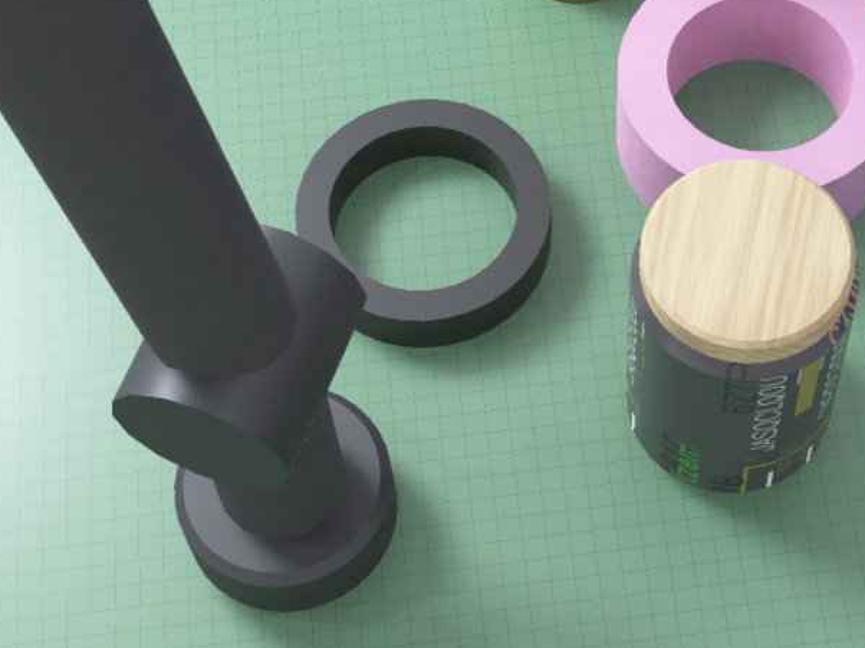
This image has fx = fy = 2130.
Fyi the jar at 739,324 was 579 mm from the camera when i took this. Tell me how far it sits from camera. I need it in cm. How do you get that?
Depth = 57.9 cm (from the question)
Answer: 57.9 cm
